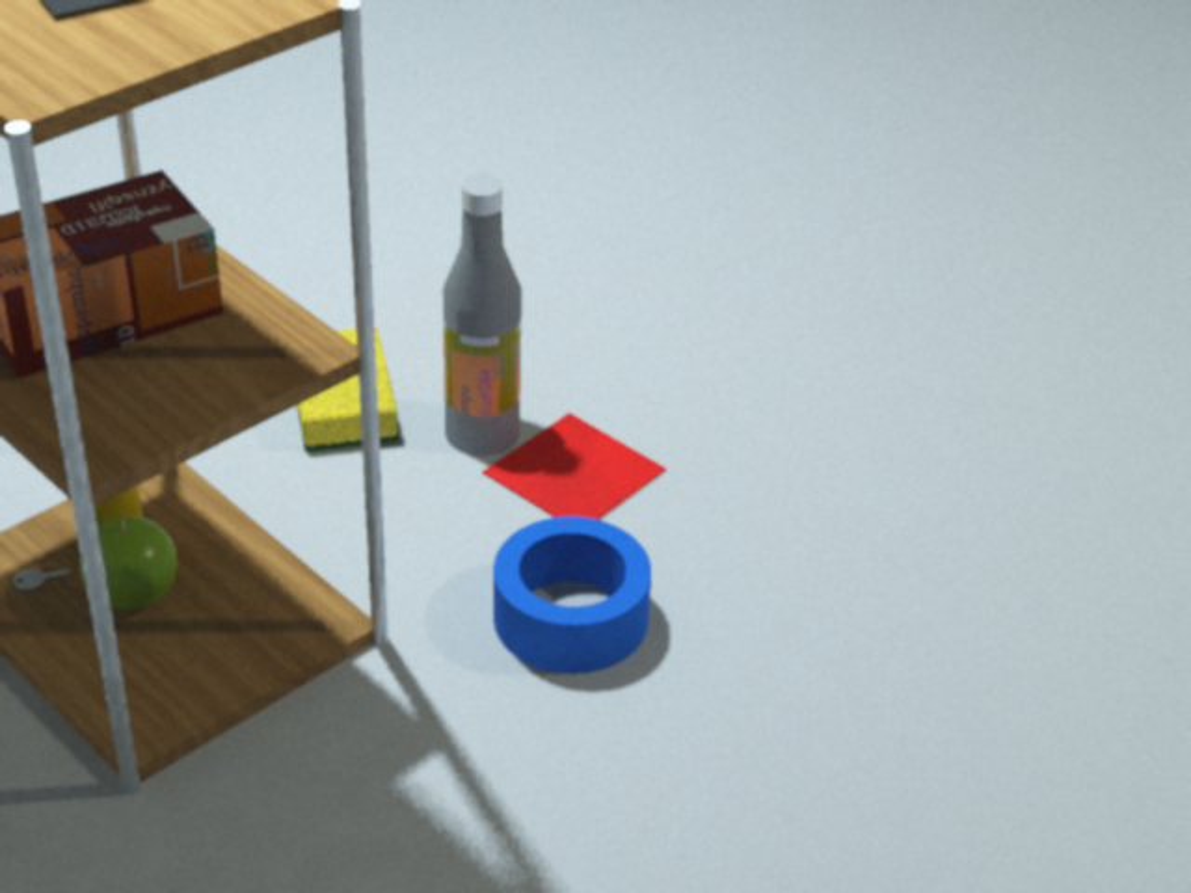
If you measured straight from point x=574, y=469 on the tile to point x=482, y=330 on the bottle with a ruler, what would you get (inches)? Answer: 5.5in
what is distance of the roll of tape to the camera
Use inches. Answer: 56.5in
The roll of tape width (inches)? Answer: 4.3in
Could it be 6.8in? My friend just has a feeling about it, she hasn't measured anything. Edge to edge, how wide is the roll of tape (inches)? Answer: 4.3in
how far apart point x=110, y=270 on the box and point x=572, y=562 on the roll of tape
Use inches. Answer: 16.3in
